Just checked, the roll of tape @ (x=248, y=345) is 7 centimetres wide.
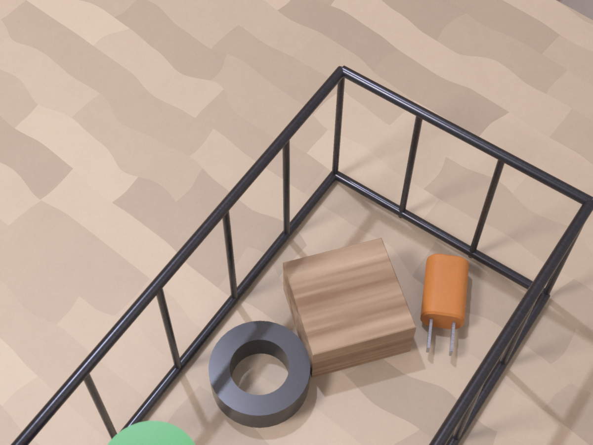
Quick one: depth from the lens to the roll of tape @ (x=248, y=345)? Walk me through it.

Actual size ≈ 7.0 cm (given)
Edges: (209, 374), (309, 374)
Size in pixels = 309 − 209 = 100 px
Focal length ≈ 980 px
Depth = focal length × actual size ÷ size in pixels = 980 × 7.0 ÷ 100 = 68.6 cm
